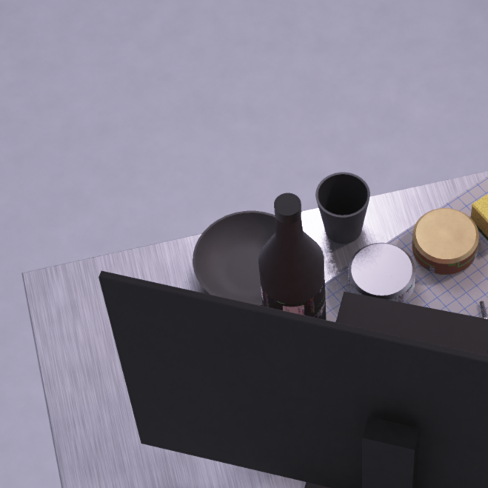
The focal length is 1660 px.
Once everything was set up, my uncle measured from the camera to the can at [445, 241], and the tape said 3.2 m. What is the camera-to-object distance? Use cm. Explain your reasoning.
Distance from the camera = 320.0 cm (as stated)
There's nothing to calculate: the depth is 320.0 cm.
